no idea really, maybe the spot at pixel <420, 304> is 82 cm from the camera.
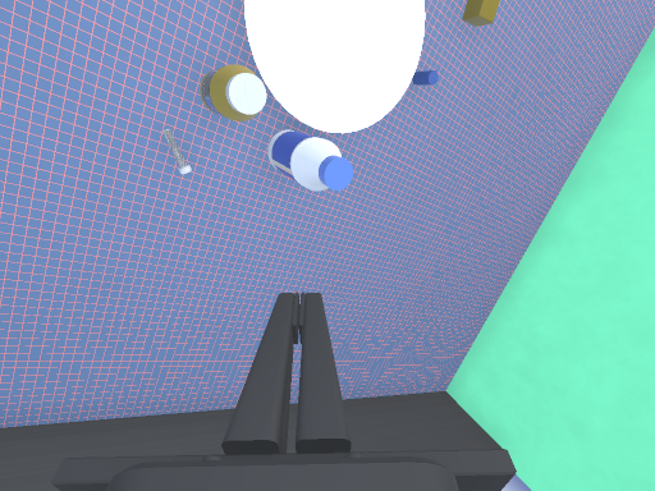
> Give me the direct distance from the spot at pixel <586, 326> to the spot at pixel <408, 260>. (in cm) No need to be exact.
39 cm
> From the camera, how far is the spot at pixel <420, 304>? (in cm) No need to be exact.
65 cm
